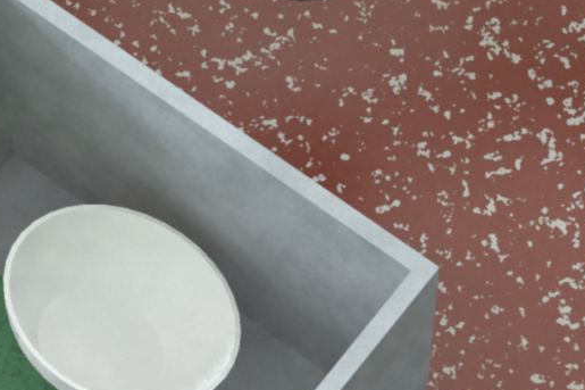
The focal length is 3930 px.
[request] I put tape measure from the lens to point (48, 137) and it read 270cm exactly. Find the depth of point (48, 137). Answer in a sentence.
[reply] Measured from the camera, point (48, 137) is 270cm away.
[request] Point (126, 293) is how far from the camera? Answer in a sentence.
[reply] The distance from the camera to point (126, 293) is 263cm.
